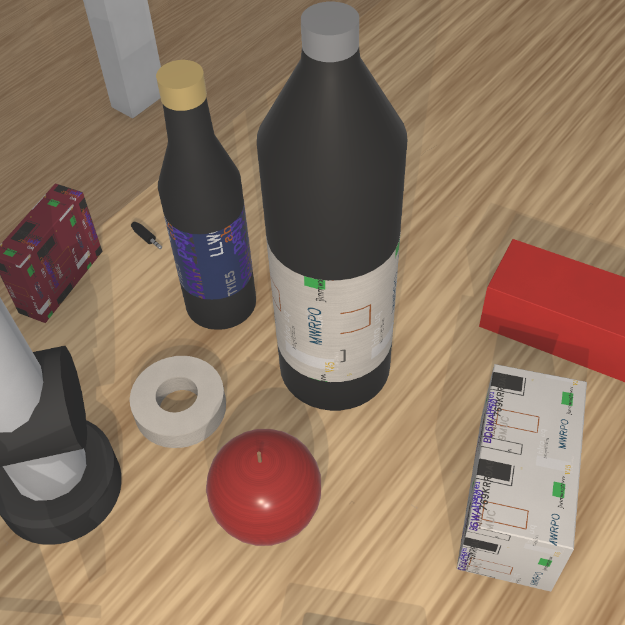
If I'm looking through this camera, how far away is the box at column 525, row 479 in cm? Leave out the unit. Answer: 53.6
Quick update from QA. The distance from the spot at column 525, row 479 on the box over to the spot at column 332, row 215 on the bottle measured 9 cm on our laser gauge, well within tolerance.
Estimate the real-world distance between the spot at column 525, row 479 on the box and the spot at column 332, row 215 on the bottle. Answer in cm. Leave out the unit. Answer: 9
